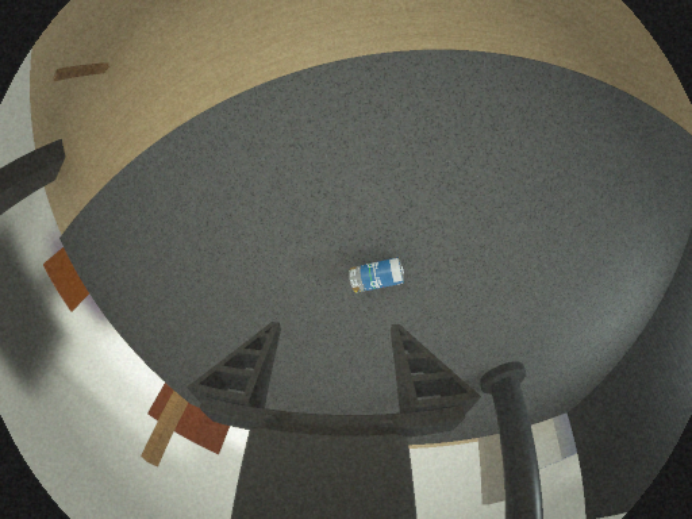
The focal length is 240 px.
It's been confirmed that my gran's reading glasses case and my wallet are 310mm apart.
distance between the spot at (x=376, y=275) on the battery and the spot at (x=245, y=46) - 1076mm
